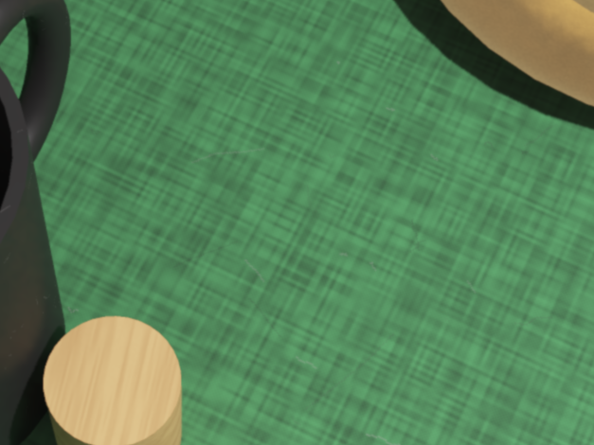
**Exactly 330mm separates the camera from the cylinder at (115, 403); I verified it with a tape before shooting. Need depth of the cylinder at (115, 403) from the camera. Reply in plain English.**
The camera is 330mm from the cylinder at (115, 403).

